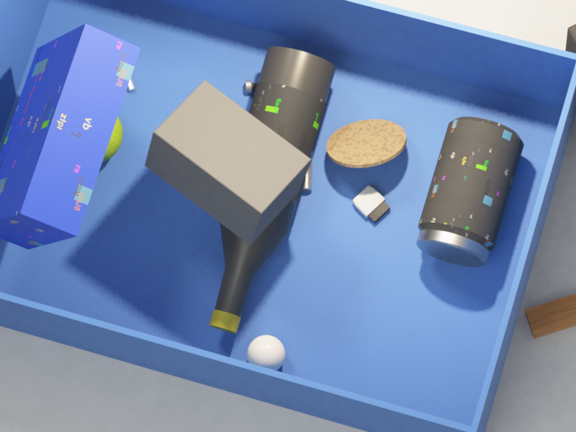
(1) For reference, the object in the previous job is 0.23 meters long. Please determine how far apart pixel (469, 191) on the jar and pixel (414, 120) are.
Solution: Roughly 0.15 meters
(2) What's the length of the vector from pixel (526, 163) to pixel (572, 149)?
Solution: Roughly 0.05 meters
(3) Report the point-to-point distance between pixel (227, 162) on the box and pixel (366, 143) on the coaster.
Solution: Roughly 0.19 meters
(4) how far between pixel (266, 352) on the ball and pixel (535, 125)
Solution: Roughly 0.38 meters
